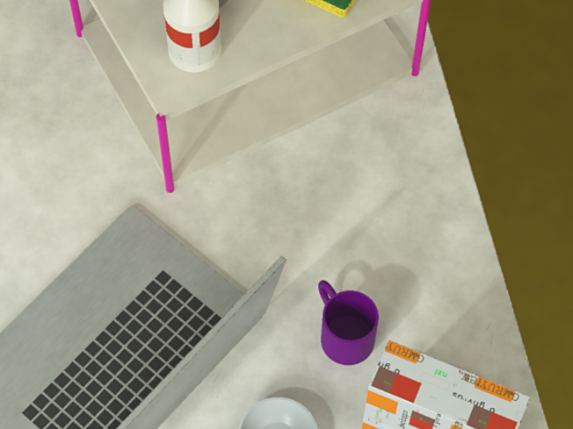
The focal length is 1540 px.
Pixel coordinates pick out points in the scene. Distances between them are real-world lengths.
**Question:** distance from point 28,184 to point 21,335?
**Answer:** Approximately 0.23 meters.

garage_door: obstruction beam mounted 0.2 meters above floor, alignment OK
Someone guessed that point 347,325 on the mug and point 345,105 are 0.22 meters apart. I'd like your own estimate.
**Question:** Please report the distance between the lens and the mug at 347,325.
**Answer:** The depth is 2.02 meters.

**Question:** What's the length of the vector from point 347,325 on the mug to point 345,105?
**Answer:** Straight line: 0.33 meters.

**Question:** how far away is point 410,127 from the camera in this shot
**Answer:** Roughly 2.16 meters.

